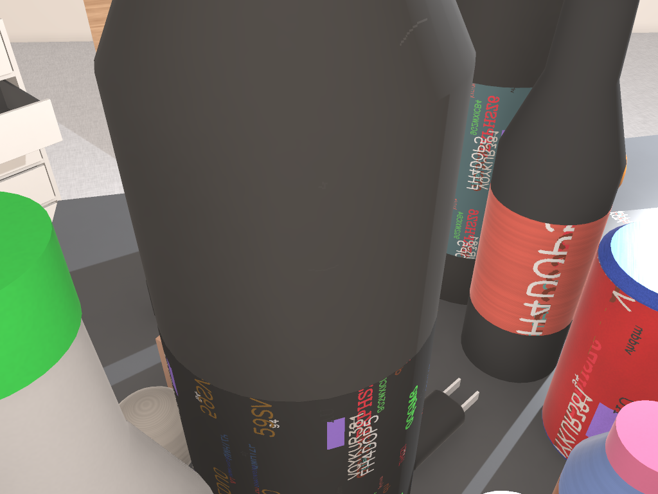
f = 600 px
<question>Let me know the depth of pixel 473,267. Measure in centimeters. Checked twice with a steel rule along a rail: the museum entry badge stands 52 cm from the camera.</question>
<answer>approx. 38.8 cm</answer>
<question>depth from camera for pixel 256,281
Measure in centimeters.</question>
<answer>approx. 13.1 cm</answer>
